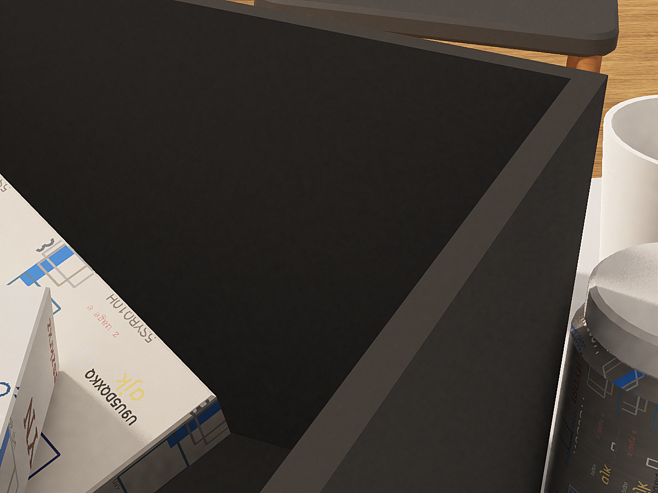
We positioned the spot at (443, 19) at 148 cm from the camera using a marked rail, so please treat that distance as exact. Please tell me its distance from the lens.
148 cm.

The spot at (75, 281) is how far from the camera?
About 33.7 cm.

